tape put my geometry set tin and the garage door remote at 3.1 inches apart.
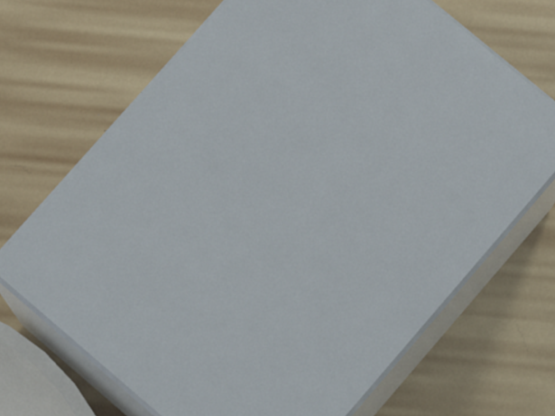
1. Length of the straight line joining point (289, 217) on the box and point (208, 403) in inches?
1.4 inches
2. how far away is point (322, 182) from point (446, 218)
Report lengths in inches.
0.9 inches
